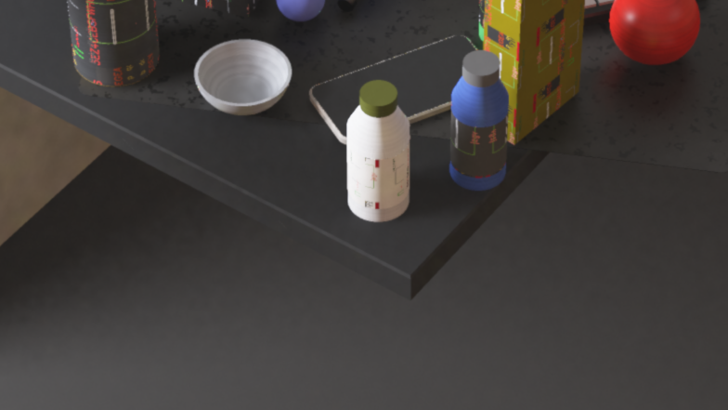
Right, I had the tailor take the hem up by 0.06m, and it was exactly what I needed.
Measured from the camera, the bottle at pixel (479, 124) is 2.28m away.
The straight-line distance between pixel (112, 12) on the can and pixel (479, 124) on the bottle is 0.33m.
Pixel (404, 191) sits 2.3m from the camera.
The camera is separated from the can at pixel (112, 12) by 2.35m.
